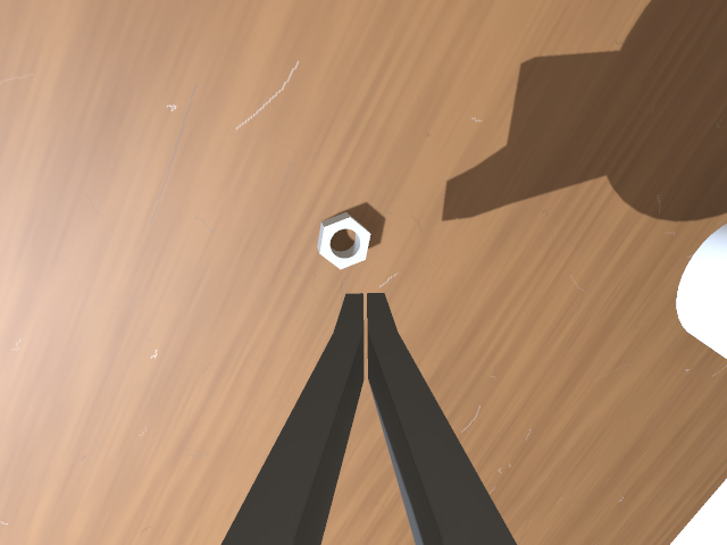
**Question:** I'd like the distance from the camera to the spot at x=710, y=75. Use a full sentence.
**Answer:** The spot at x=710, y=75 sits 155 mm from the camera.

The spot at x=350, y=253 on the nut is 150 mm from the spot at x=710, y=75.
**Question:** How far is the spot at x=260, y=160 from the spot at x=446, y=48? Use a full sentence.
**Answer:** In the real scene, the spot at x=260, y=160 and the spot at x=446, y=48 are separated by 69 mm, point to point.

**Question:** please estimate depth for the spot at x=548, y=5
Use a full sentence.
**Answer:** The depth of the spot at x=548, y=5 is 133 mm.

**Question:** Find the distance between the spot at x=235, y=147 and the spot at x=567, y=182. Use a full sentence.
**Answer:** Between the spot at x=235, y=147 and the spot at x=567, y=182, the distance is 120 mm.

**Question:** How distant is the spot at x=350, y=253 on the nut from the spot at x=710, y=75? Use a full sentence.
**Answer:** The segment joining the spot at x=350, y=253 on the nut and the spot at x=710, y=75 has a length of 150 mm.

